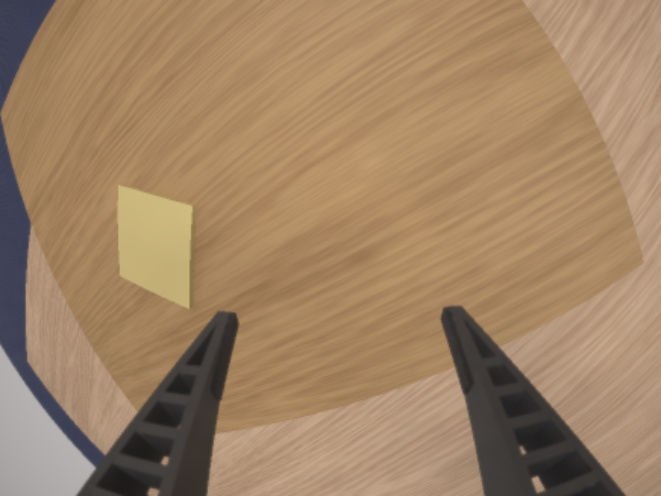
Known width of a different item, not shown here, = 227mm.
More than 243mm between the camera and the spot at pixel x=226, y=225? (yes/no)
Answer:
No
